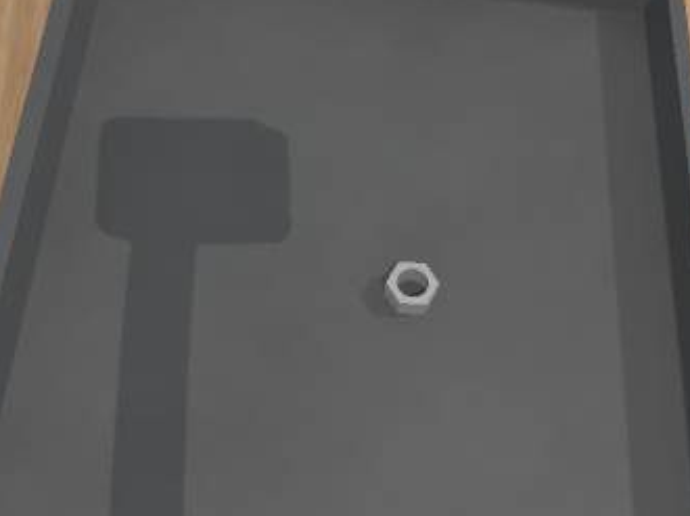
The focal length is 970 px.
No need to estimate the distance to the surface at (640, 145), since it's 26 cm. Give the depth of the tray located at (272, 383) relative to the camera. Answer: The distance from the camera to the tray located at (272, 383) is 22.2 cm.
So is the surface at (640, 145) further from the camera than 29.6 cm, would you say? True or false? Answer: false
